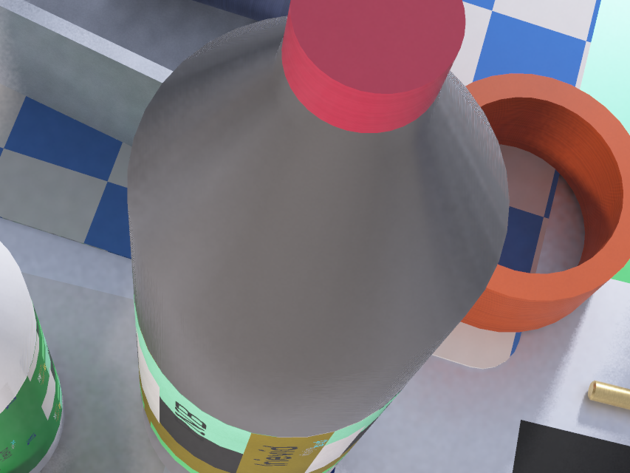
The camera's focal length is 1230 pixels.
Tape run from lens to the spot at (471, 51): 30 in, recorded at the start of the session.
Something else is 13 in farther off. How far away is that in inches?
43
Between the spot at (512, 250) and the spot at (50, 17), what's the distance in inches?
11.5
